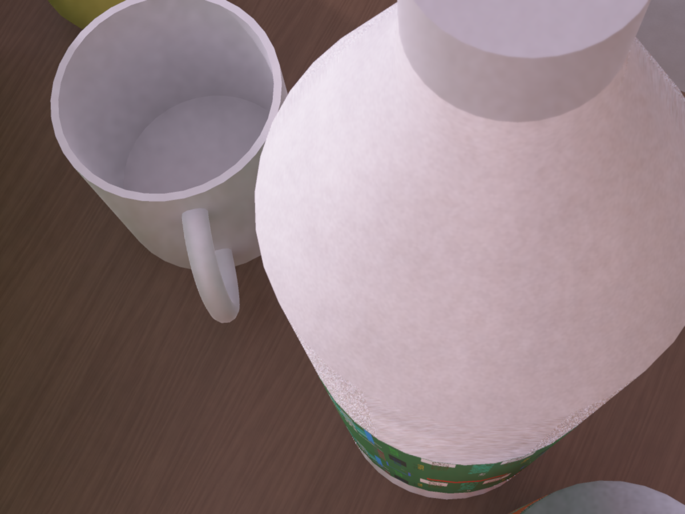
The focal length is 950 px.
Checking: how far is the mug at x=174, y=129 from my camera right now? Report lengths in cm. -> Roughly 44 cm
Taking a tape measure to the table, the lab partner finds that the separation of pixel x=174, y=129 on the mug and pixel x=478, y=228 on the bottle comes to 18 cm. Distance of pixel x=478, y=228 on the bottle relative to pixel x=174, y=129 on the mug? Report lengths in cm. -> 18 cm
